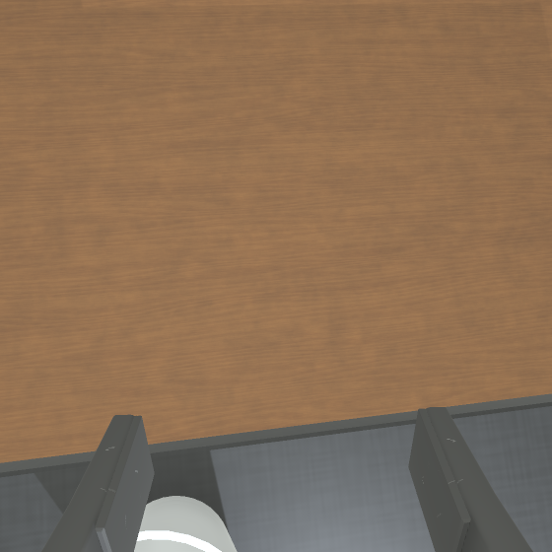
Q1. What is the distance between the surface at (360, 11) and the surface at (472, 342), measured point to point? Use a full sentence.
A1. The segment joining the surface at (360, 11) and the surface at (472, 342) has a length of 91.4 centimetres.

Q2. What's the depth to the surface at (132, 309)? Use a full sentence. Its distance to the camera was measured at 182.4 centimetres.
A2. Measured from the camera, the surface at (132, 309) is 182.4 centimetres away.

